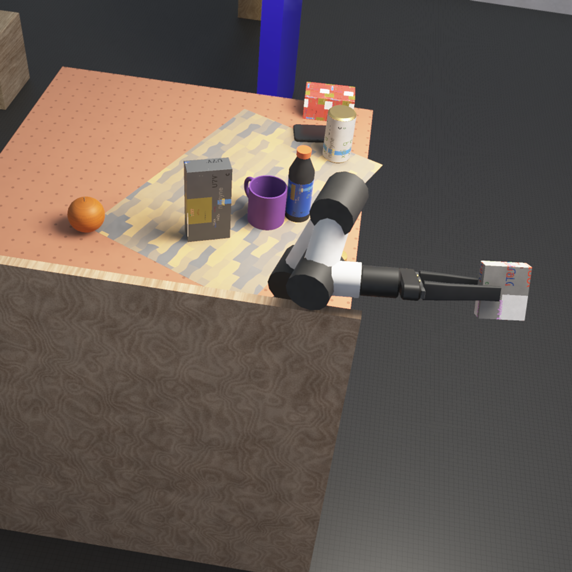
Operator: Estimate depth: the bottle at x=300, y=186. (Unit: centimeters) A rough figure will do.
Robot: approx. 162 centimeters
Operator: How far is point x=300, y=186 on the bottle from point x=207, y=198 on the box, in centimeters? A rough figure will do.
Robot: approx. 20 centimeters
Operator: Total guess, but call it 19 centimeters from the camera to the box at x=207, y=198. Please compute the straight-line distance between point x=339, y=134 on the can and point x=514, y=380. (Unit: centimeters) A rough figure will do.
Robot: approx. 106 centimeters
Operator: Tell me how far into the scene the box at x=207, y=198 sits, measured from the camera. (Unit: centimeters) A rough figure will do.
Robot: approx. 155 centimeters
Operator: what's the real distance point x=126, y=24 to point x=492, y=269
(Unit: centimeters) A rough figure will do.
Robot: approx. 315 centimeters
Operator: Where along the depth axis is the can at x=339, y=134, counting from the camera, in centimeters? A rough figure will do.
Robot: approx. 180 centimeters
